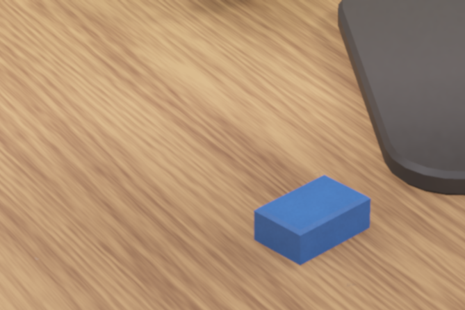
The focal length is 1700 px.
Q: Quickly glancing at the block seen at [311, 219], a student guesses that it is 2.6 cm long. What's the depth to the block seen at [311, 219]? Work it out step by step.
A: True span ≈ 3.8 cm
Edge pixels: (263, 244), (363, 194)
Span in pixels = sqrt((363 - 263)^2 + (244 - 194)^2) = 112 px
Distance from the camera = focal length * true span / span in pixels = 1700 * 3.8 / 112 = 57.7 cm
